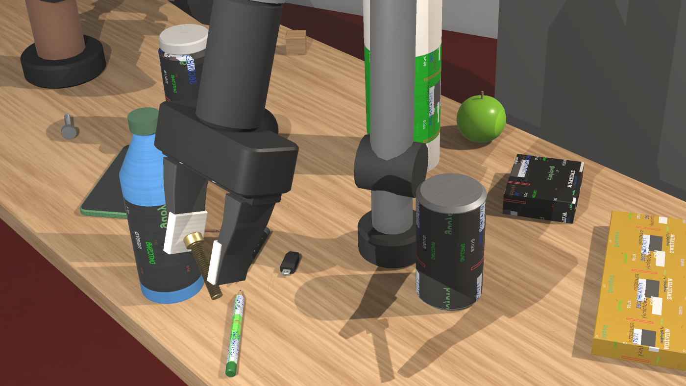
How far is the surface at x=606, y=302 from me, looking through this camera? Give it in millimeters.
926 mm or so.
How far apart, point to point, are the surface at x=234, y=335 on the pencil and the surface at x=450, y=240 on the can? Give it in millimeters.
Roughly 221 mm.
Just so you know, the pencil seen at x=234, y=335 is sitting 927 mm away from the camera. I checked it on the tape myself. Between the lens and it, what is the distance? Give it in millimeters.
That's 927 mm.
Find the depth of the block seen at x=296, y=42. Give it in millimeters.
1446 mm.
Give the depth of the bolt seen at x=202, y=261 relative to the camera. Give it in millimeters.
Depth: 630 mm.
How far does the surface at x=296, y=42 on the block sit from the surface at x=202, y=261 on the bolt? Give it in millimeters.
It comes to 859 mm.
